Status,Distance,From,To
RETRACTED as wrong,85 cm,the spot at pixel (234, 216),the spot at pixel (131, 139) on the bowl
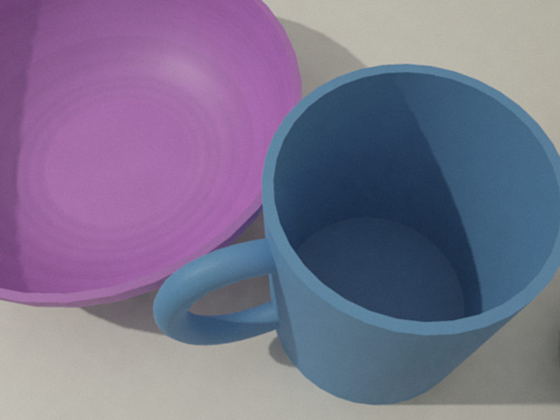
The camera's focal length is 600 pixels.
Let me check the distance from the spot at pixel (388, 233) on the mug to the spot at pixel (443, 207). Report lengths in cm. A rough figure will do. 3 cm
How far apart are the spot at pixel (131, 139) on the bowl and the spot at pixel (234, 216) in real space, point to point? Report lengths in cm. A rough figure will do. 7 cm
